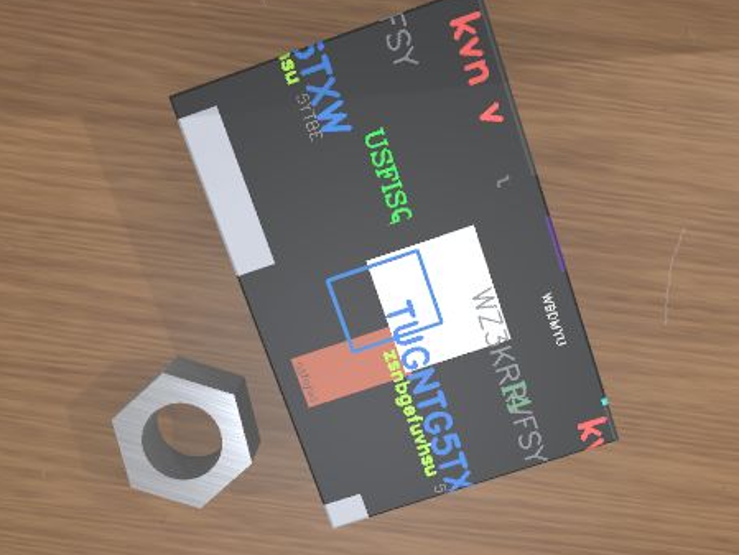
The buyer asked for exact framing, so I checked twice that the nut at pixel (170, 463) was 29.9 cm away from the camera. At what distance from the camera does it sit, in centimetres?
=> Using the given value, 29.9 cm.
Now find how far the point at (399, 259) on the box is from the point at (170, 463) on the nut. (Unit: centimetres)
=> I get 9.7 cm.
